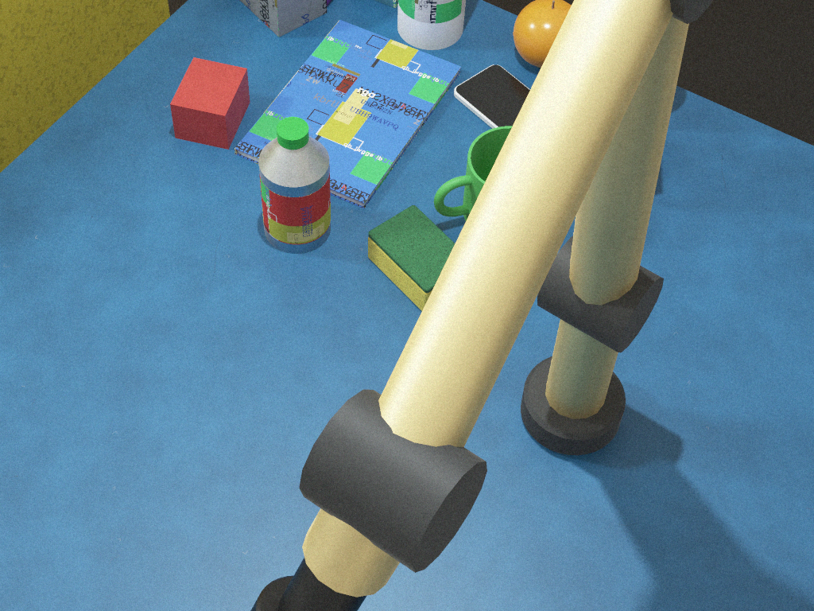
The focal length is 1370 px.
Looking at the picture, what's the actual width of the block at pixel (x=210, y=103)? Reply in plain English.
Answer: Probably around 8 cm.
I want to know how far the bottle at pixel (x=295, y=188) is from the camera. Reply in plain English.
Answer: Roughly 129 cm.
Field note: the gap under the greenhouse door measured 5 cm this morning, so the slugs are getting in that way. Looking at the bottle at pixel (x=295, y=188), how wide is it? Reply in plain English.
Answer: 7 cm wide.
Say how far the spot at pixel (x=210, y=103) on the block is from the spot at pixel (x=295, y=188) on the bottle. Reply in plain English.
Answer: About 19 cm apart.
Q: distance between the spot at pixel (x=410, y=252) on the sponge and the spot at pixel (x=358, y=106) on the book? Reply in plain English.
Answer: About 23 cm apart.
